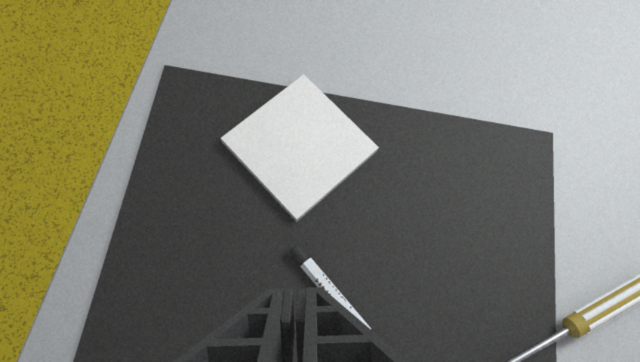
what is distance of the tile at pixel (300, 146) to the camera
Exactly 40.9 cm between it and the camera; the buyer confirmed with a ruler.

The camera is 40.9 cm from the tile at pixel (300, 146).

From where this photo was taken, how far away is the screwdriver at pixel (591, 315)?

37 cm.

